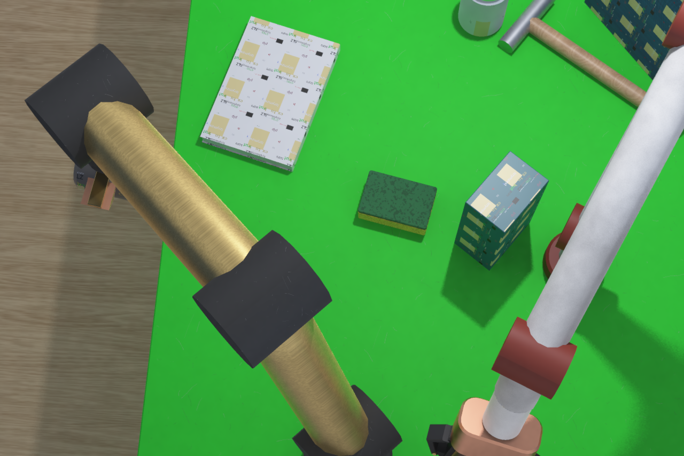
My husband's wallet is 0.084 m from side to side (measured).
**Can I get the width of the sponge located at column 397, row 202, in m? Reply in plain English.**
The physical width of the sponge located at column 397, row 202 comes out to 0.07 m.

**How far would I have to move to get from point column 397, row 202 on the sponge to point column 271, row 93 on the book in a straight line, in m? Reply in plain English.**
From point column 397, row 202 on the sponge to point column 271, row 93 on the book it is 0.25 m.

